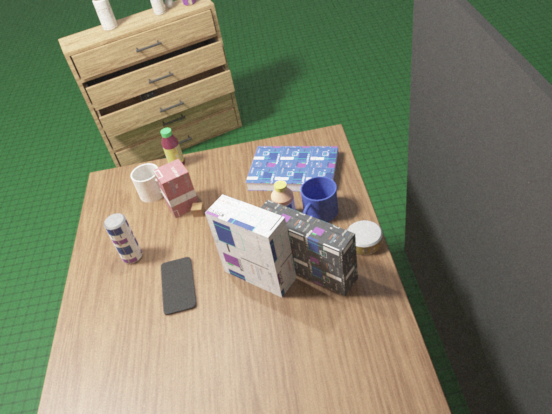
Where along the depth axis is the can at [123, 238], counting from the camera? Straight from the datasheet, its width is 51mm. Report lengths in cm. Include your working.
Real size: about 5.1 cm (as stated)
Edges: (113, 243), (133, 233)
Apparent size = sqrt((133 - 113)^2 + (243 - 233)^2) = 22 px
Focal length: about 520 px
Distance = focal length * real size / apparent size = 520 * 5.1 / 22 = 120.5 cm
